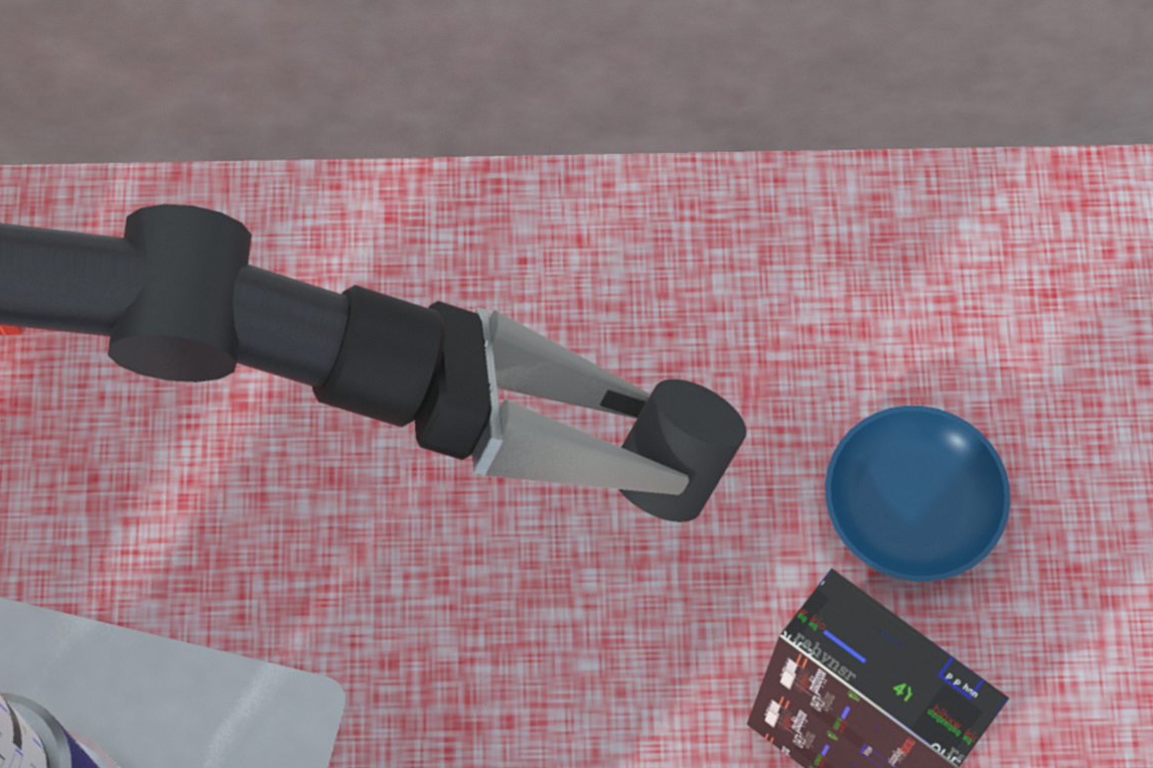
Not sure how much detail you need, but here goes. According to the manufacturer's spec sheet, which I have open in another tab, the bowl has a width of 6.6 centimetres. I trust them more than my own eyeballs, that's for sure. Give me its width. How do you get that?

Physical size = 6.6 cm (from the question)
Answer: 6.6 cm
